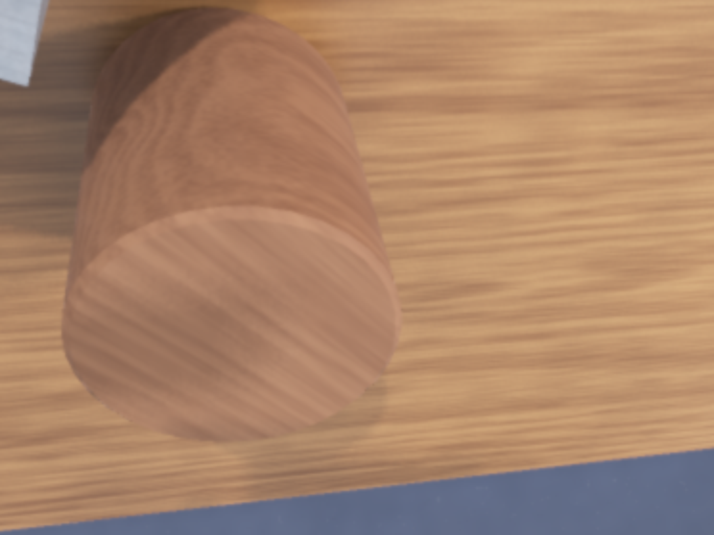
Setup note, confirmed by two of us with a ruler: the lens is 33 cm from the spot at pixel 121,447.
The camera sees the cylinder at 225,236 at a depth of 15.2 cm.
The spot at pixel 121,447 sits 33 cm from the camera.
